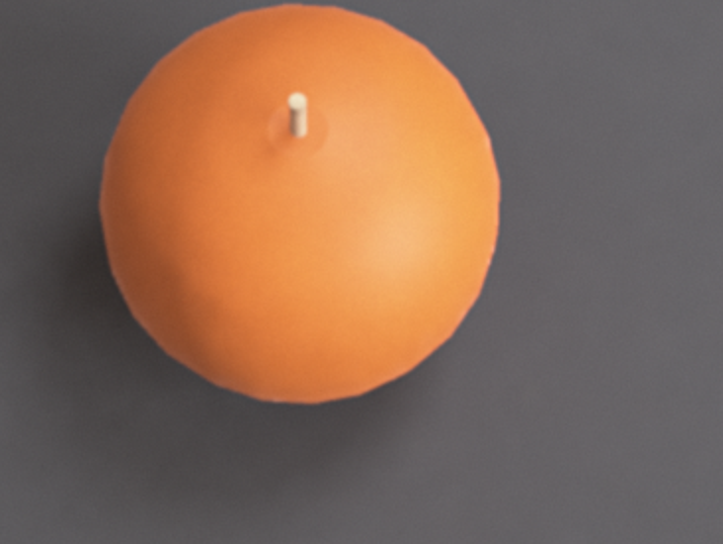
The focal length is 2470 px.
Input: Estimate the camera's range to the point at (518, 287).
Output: 418 mm
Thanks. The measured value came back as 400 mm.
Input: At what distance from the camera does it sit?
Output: 400 mm
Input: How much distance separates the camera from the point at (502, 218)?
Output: 404 mm
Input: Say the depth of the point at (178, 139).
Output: 352 mm
